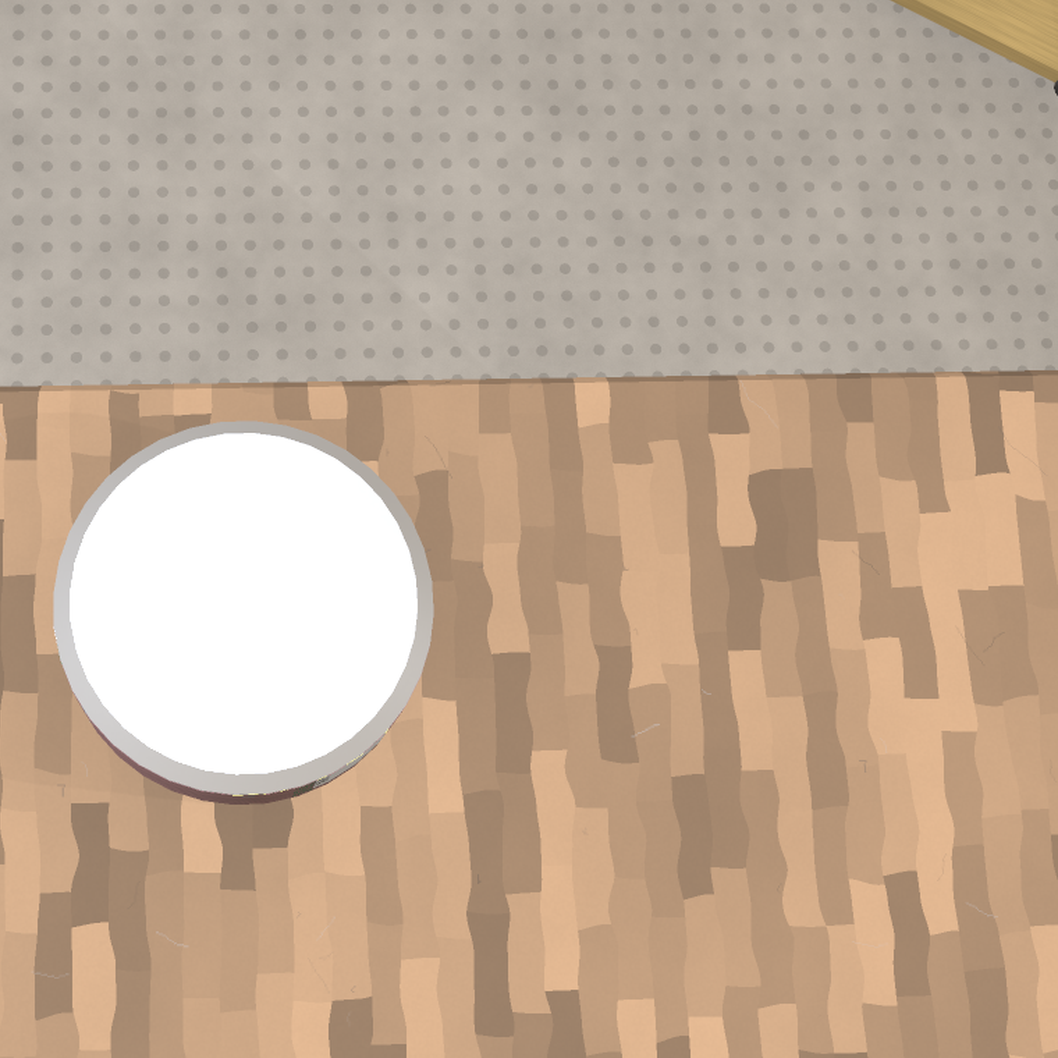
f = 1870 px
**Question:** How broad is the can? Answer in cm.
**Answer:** Probably around 8.3 cm.

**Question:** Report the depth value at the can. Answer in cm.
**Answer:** That's 41.4 cm.

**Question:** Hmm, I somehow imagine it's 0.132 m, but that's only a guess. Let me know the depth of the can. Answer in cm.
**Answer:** It's 41.4 cm away.

